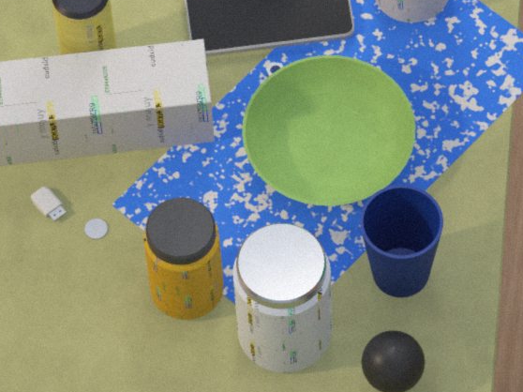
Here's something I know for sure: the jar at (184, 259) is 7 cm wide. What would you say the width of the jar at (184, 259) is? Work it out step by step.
Physical size ≈ 7.0 cm (given)
No estimate is needed, so the answer is 7.0 cm.
